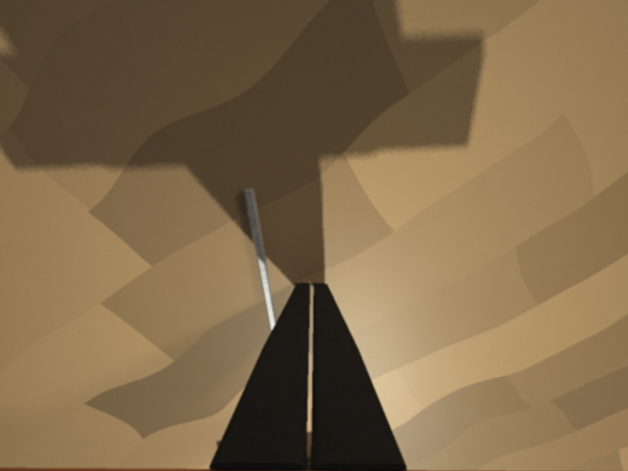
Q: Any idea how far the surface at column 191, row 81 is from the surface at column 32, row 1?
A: about 3.7 centimeters
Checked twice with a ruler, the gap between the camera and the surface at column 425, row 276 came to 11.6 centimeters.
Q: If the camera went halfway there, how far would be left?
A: 5.8 centimeters
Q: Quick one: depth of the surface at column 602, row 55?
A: about 9 centimeters
